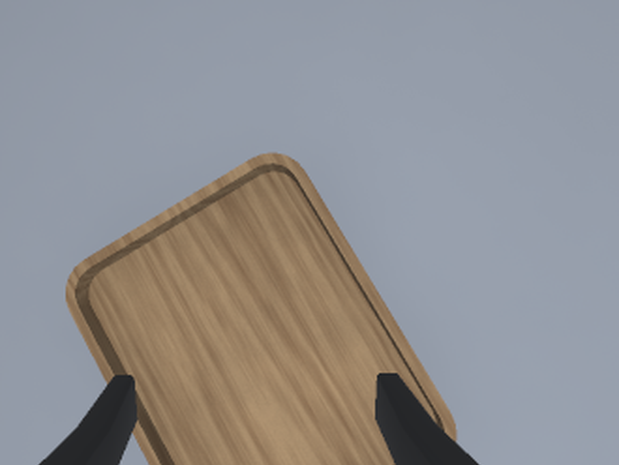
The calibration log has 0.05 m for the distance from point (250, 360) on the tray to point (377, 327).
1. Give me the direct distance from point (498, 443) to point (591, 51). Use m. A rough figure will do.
Straight line: 0.15 m.
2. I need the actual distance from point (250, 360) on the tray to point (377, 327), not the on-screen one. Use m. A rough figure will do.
The answer is 0.05 m.
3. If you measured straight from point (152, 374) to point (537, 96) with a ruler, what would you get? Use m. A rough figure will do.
I get 0.18 m.
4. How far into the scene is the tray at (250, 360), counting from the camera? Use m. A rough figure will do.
Depth: 0.2 m.
